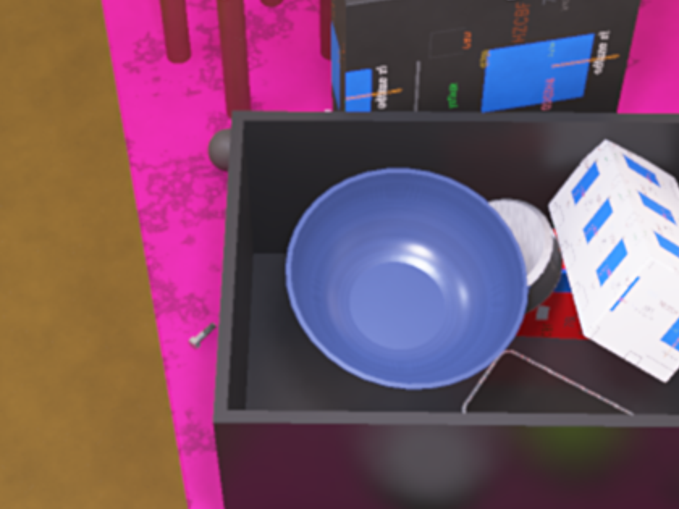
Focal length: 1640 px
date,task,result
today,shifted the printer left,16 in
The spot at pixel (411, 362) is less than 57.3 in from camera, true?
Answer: Yes
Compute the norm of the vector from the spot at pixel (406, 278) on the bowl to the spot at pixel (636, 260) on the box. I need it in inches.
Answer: 7 in
